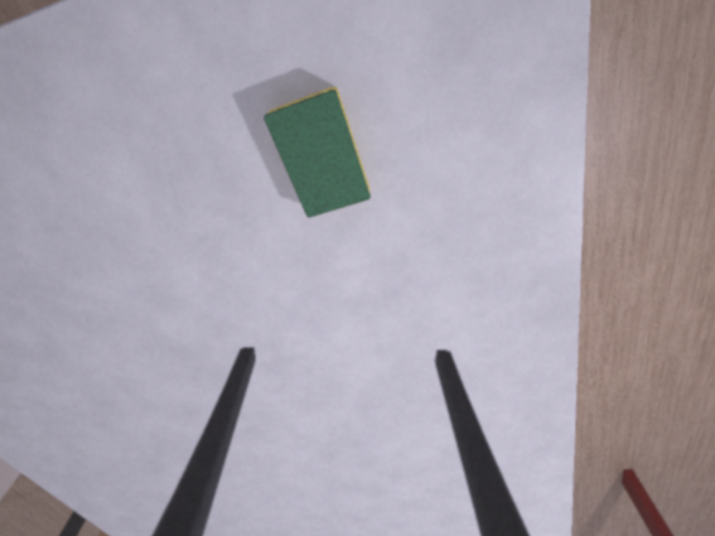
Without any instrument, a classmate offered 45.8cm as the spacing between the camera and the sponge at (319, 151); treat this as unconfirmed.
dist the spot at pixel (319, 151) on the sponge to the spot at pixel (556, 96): 21.9cm
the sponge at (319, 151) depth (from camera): 33.7cm
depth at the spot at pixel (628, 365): 174.8cm
